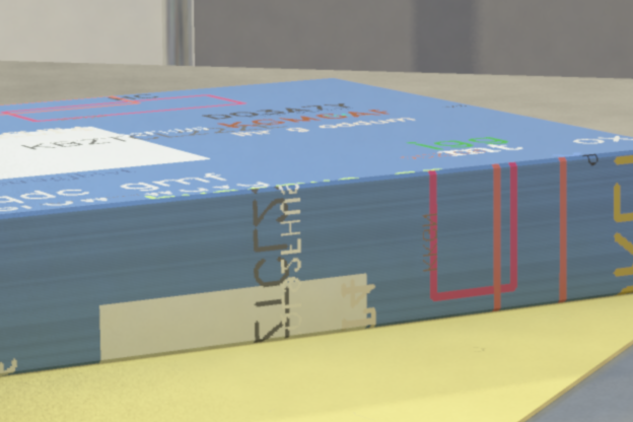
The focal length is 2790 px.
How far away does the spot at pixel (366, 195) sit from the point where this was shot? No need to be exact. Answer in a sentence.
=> I'd say 58 centimeters.
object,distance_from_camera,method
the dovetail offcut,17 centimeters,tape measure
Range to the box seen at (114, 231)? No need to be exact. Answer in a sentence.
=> I'd say 55 centimeters.
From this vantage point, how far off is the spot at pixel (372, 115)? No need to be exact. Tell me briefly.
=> Around 67 centimeters.
